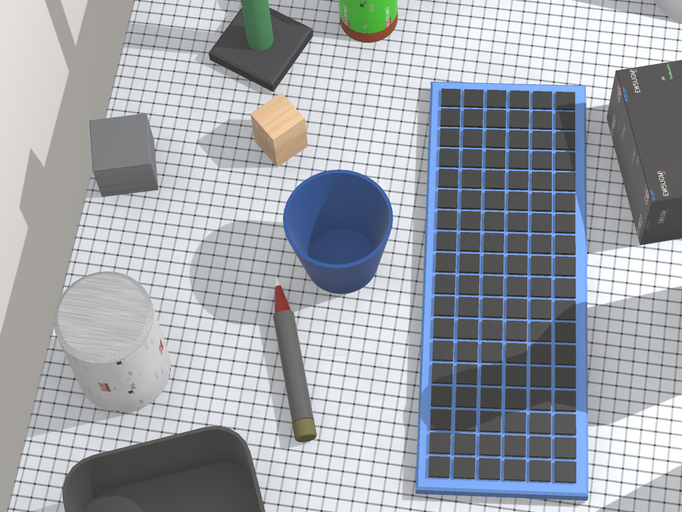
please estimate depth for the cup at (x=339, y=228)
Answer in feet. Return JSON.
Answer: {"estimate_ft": 4.7}
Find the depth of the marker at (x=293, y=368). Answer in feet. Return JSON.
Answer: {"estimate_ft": 4.5}
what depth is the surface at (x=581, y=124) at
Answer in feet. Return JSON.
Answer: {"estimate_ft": 4.8}
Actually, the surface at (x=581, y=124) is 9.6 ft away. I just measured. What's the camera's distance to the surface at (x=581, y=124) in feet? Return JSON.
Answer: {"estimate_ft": 9.6}
